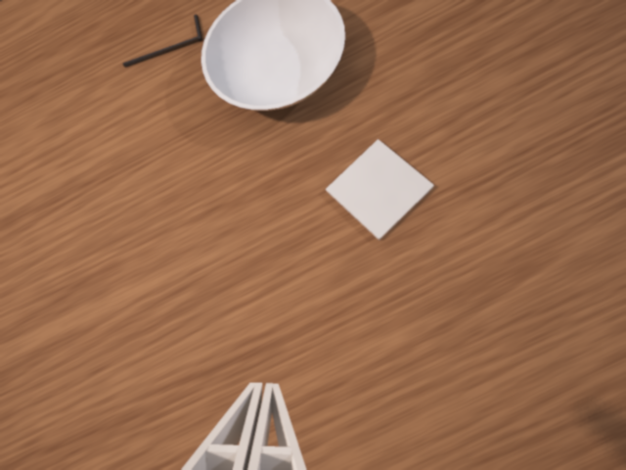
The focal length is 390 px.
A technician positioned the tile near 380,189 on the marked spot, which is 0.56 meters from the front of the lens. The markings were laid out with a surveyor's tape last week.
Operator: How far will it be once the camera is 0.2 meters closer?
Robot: 0.36 meters
